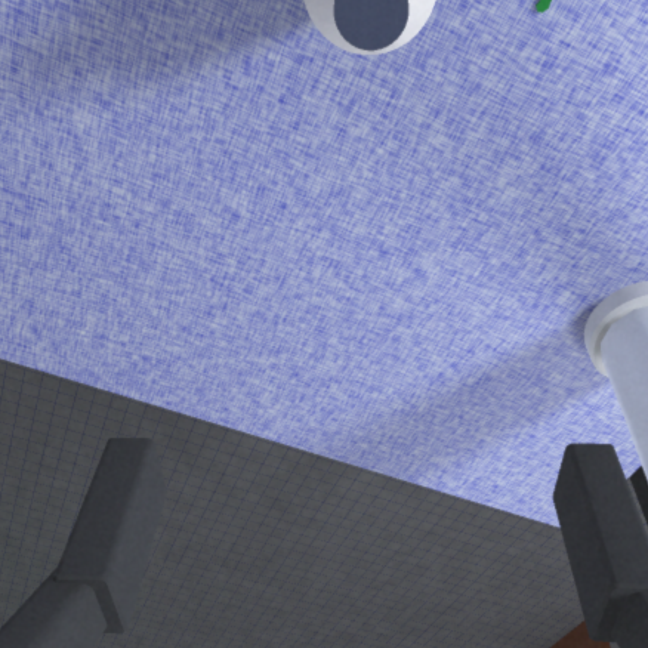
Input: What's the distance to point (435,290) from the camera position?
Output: ~21.4in.
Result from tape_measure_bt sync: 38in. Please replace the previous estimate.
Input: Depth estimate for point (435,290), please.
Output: 38in.
